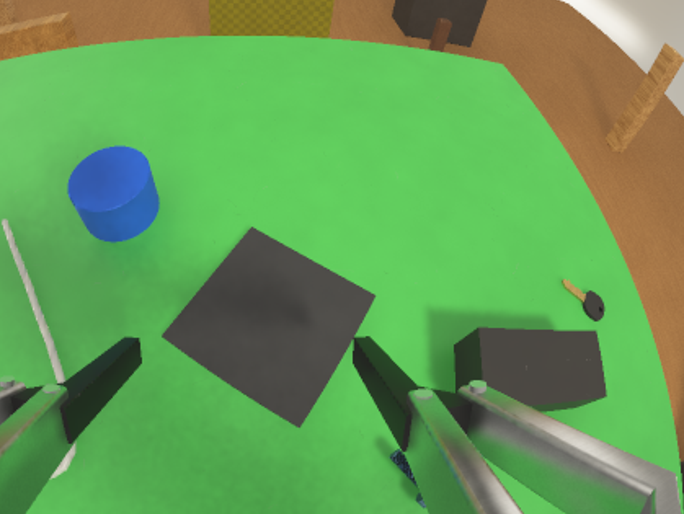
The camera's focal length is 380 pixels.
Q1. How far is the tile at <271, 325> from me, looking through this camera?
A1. Roughly 172 mm

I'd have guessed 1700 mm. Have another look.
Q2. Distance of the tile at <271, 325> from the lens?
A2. Roughly 172 mm

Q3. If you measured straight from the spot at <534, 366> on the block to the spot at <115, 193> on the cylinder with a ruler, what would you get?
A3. Roughly 221 mm

